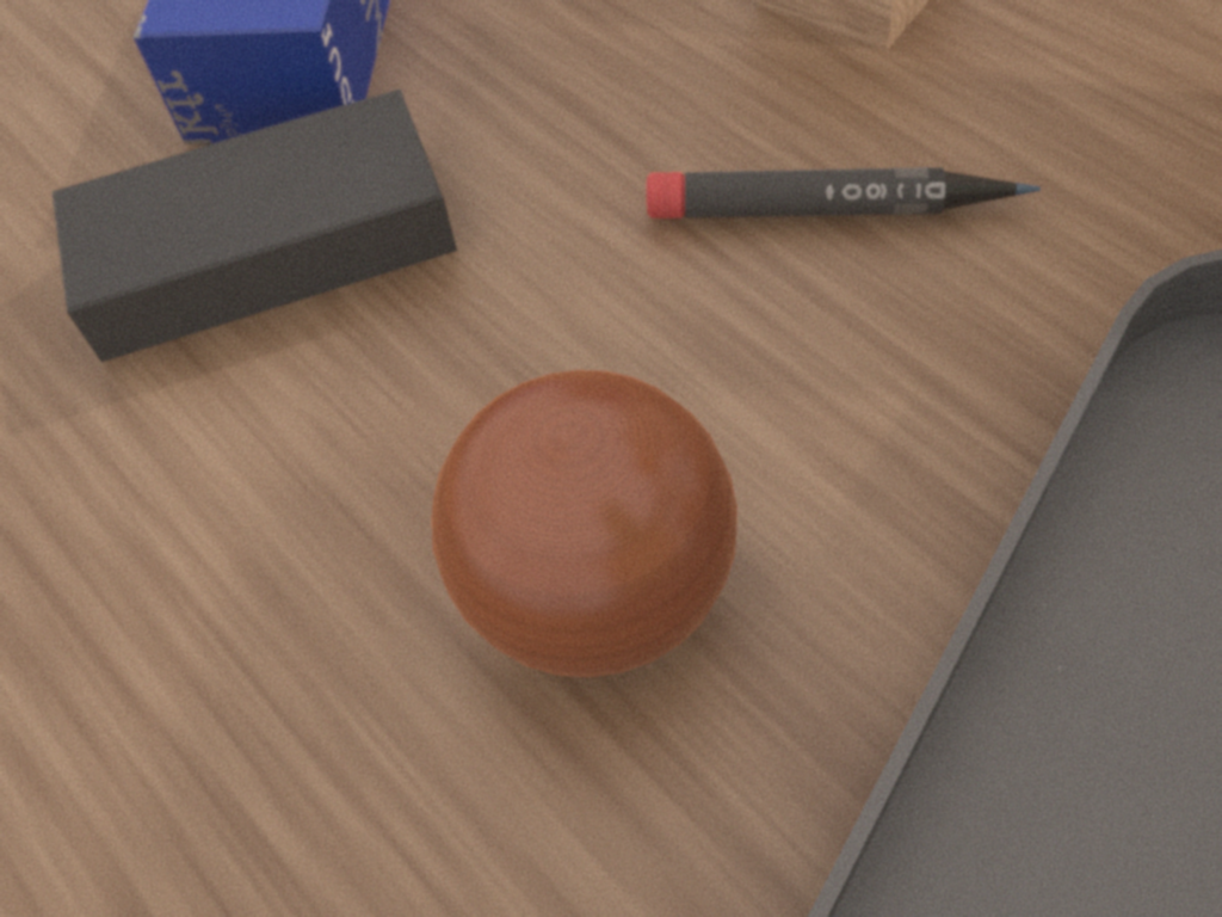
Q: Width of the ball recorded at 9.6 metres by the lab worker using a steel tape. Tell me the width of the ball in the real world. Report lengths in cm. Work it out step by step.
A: 9.6 metres can't be right, so I'll go by the picture.
Distance: about 21.3 cm
Edge pixels: (432, 523), (736, 523)
Size in pixels = 736 - 432 = 304 px
Focal length: about 1210 px
Real size = distance * size in pixels / focal length = 21.3 * 304 / 1210 = 5.4 cm
